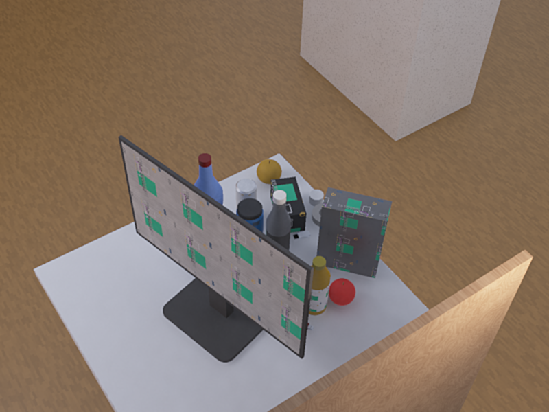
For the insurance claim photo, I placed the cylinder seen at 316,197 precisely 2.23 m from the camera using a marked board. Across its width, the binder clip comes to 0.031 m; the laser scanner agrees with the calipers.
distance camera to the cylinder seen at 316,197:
2.23 m
